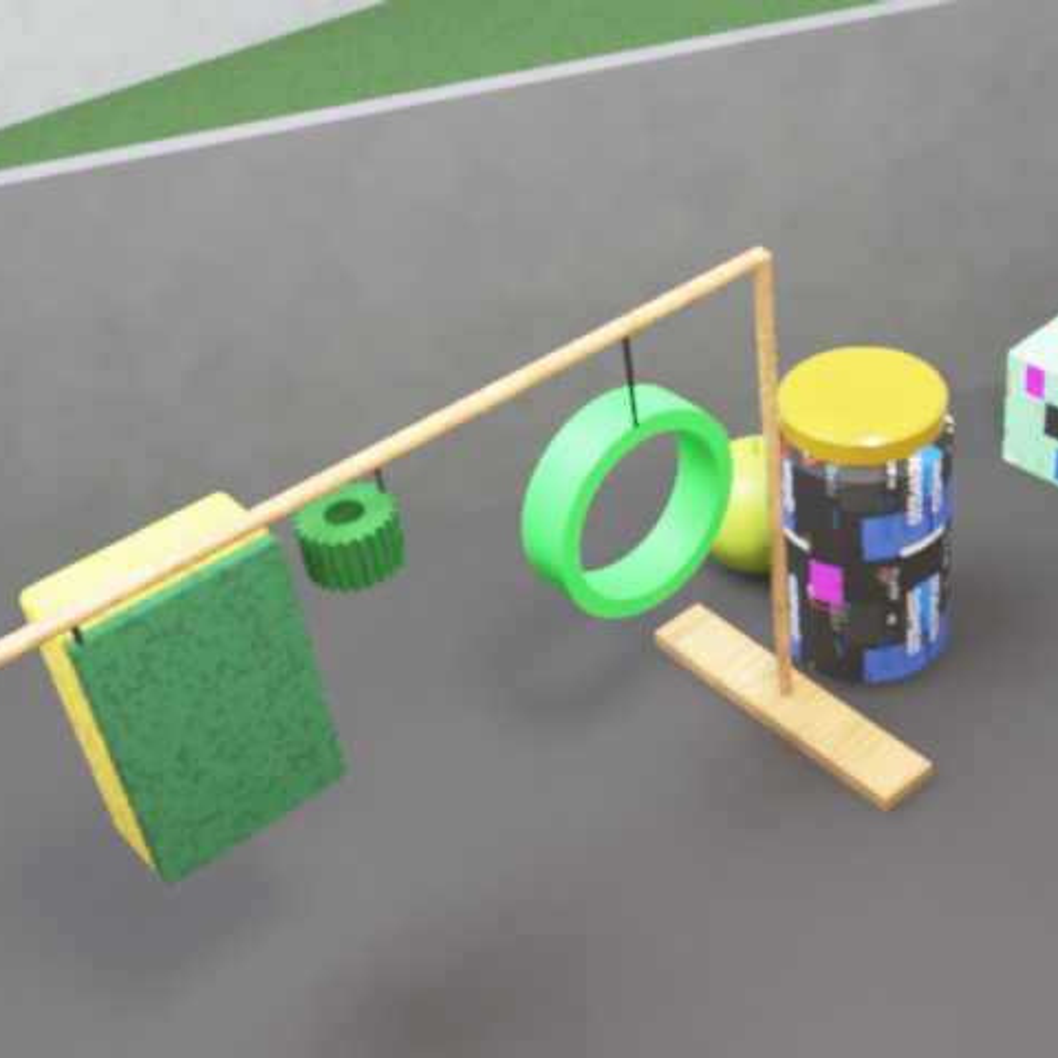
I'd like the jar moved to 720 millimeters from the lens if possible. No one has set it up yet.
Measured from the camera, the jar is 752 millimeters away.
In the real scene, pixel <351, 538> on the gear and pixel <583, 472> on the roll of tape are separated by 114 millimeters, point to point.
